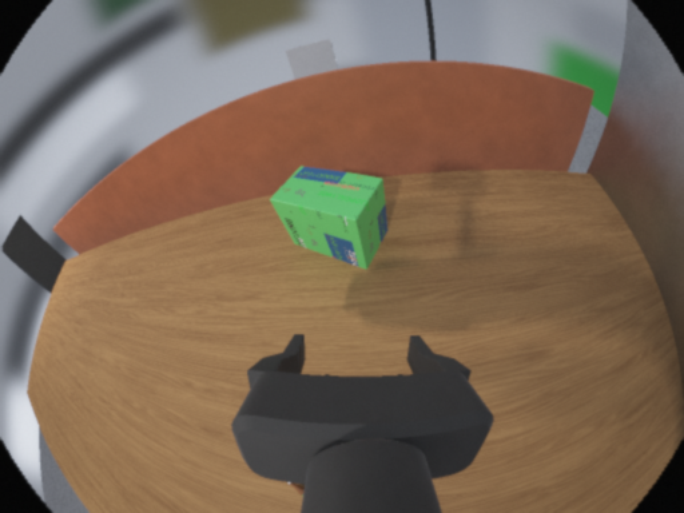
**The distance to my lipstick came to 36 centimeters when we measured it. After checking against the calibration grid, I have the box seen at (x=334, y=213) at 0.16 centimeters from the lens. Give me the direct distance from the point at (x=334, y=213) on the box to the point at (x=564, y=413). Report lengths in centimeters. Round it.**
~32 centimeters

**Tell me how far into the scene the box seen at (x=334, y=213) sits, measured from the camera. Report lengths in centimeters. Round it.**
Roughly 22 centimeters. The 0.16 centimeters figure must have the wrong number or unit.

